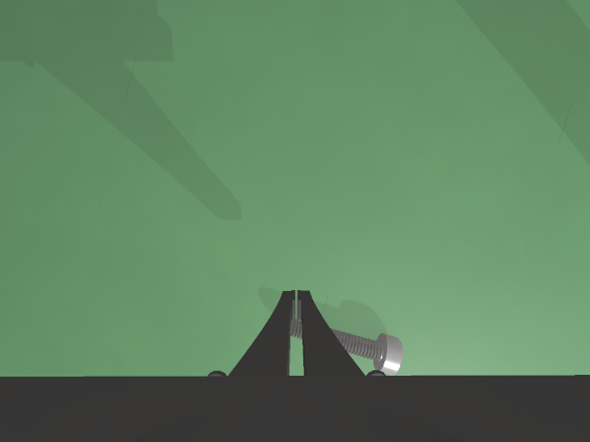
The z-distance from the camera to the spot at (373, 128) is 18.9 centimeters.
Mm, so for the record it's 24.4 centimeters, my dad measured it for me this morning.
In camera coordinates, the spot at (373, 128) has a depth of 24.4 centimeters.
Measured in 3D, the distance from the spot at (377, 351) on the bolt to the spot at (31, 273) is 30.5 centimeters.
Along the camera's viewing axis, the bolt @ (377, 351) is 23 centimeters out.
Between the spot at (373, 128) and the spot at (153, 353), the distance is 27.5 centimeters.
